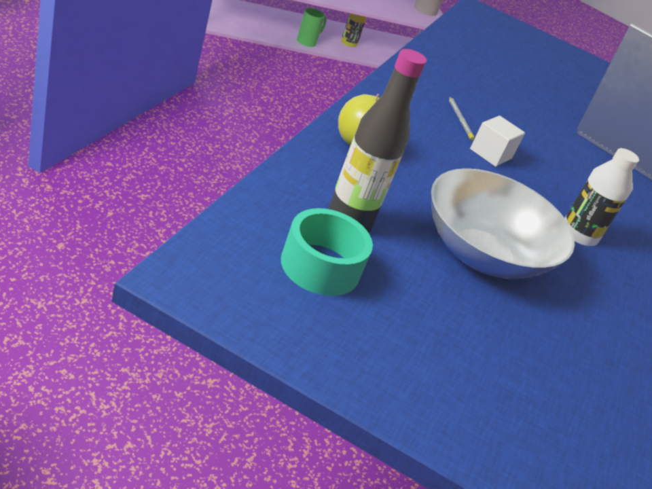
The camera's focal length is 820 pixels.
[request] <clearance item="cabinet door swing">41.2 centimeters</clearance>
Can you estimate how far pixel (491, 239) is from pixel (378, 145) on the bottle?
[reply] About 24.4 centimeters.
